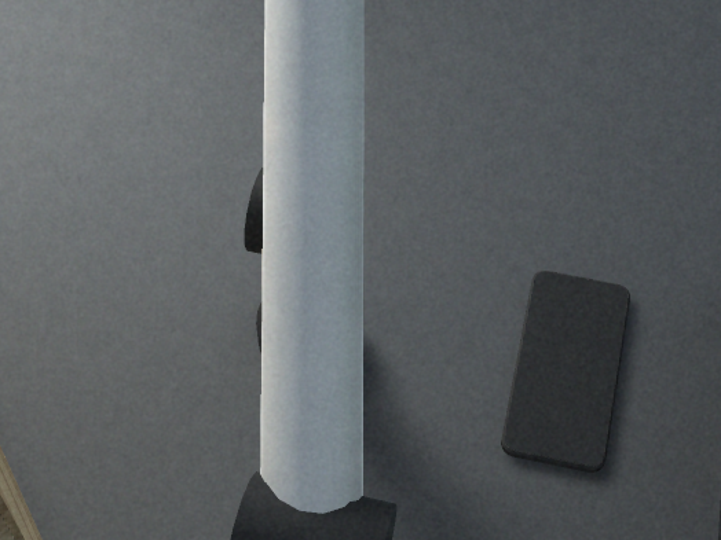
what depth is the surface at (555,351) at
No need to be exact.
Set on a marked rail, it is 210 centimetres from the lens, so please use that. 210 centimetres
